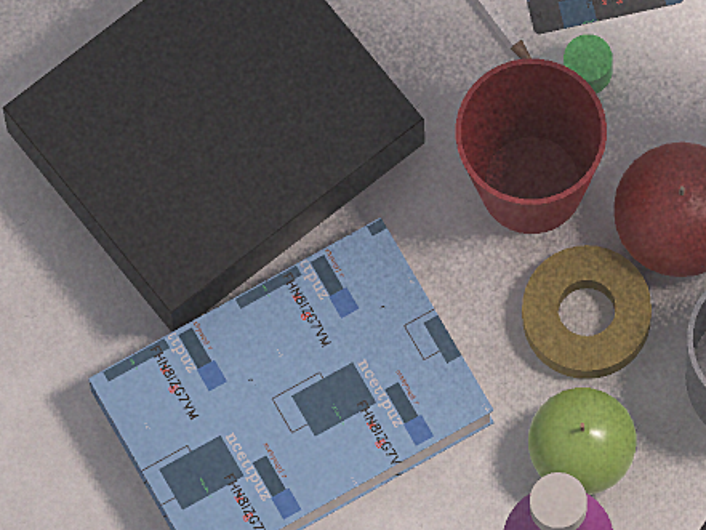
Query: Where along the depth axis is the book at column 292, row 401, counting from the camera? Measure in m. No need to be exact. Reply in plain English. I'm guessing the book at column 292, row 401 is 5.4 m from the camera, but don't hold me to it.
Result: 5.2 m from the camera.
